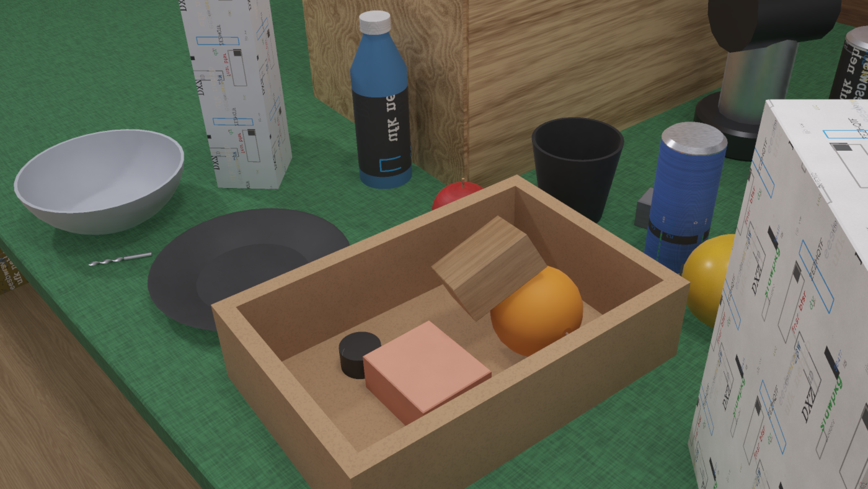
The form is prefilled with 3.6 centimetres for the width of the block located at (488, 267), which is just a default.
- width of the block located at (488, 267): 7.1 centimetres
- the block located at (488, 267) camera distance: 61.1 centimetres
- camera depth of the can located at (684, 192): 69.3 centimetres
